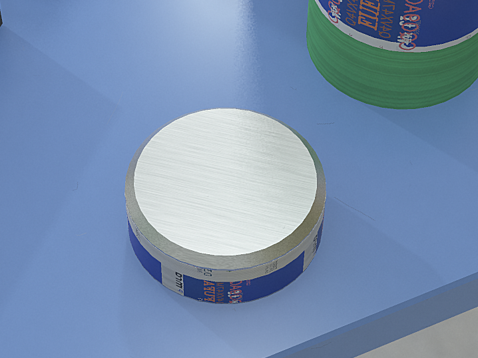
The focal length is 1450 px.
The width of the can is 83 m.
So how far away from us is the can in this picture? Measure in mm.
The camera is 601 millimetres from the can.
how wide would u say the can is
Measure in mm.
It looks closer to 83 millimetres, so I'd double-check that 83 m.
